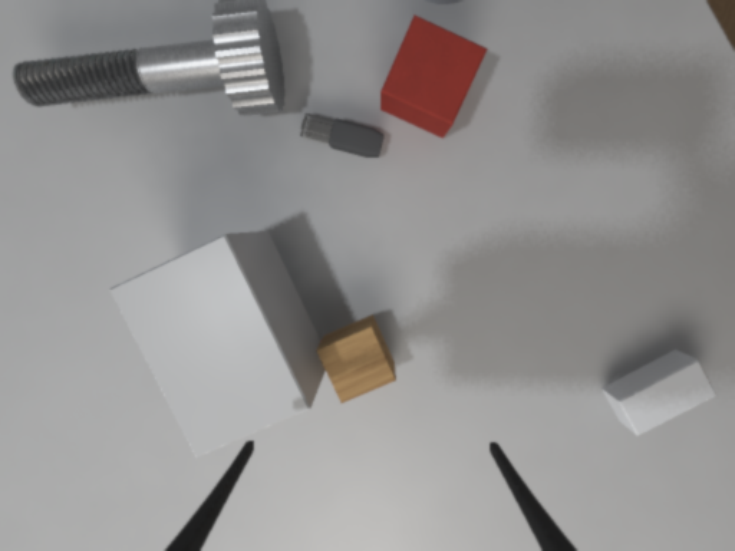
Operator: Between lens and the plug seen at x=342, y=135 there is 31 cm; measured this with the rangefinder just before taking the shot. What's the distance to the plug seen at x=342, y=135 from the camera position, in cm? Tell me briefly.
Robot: 31 centimetres, going by the figure you gave.
